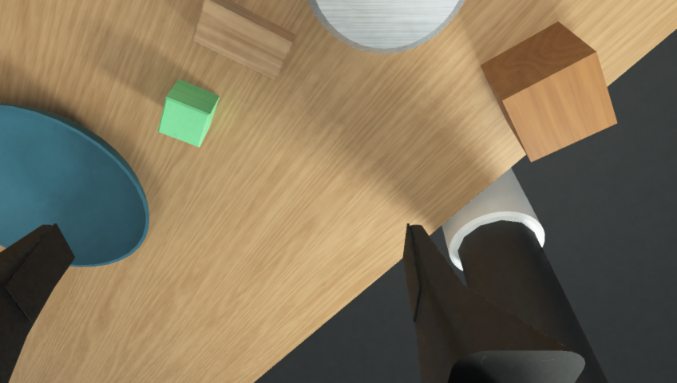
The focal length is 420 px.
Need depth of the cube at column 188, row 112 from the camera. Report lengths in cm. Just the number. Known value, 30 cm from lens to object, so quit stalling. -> 30
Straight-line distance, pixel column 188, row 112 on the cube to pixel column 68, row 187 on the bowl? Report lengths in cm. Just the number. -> 16.8
